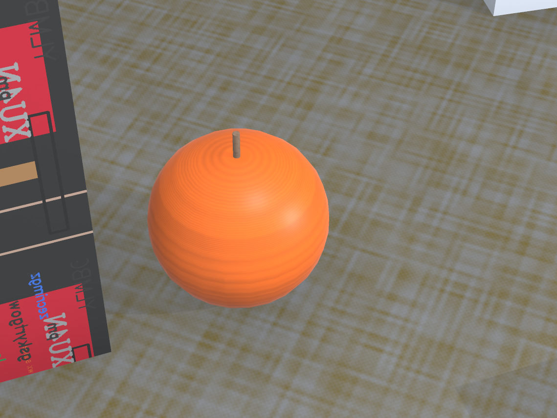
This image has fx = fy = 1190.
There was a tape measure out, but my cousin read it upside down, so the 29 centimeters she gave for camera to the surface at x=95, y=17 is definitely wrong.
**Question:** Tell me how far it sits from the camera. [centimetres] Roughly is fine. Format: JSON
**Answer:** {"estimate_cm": 56}

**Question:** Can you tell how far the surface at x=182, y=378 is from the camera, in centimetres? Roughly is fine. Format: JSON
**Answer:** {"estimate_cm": 41}

